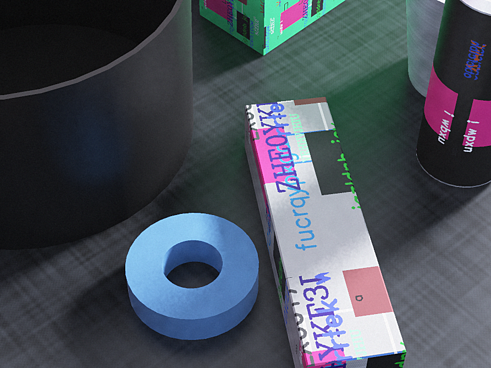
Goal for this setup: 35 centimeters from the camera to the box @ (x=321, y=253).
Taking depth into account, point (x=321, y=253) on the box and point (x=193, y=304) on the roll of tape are 7 centimeters apart.
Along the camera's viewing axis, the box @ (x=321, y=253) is 49 centimeters out.
